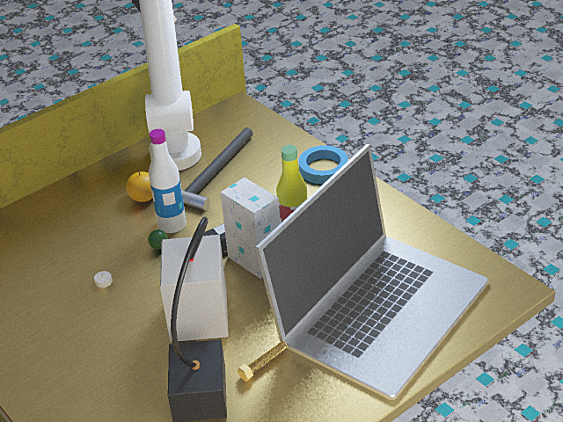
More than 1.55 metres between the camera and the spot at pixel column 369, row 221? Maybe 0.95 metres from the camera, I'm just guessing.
yes
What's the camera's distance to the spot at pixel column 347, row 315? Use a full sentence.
The spot at pixel column 347, row 315 has a depth from the camera of 1.87 metres.
